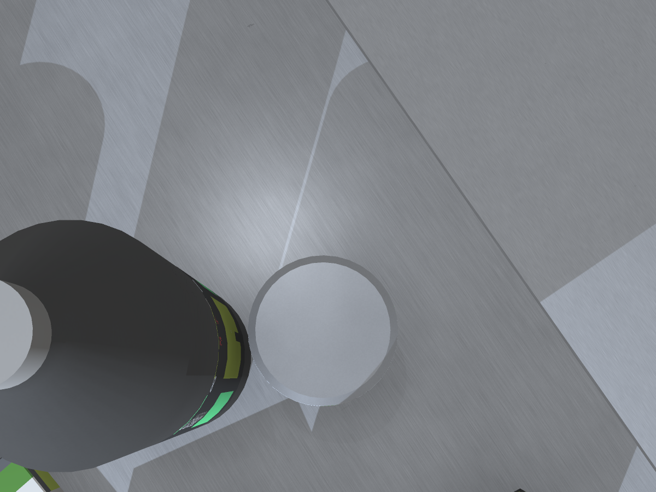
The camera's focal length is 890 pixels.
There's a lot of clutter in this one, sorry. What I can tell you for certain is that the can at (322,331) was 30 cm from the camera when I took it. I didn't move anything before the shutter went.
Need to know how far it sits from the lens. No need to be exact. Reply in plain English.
In camera coordinates, the can at (322,331) has a depth of 30 cm.
